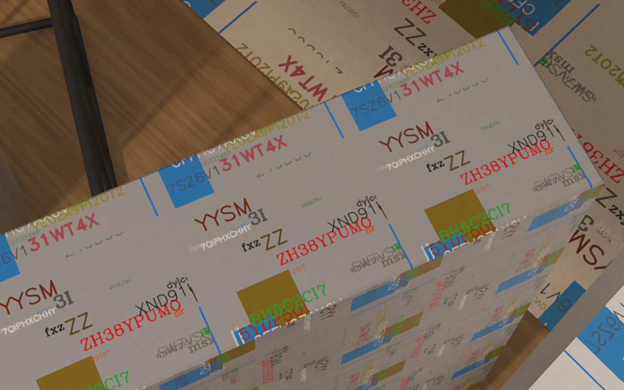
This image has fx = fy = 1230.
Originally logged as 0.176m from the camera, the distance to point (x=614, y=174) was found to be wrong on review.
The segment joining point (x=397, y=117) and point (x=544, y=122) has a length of 0.043m.
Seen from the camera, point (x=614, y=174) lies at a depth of 1.522m.
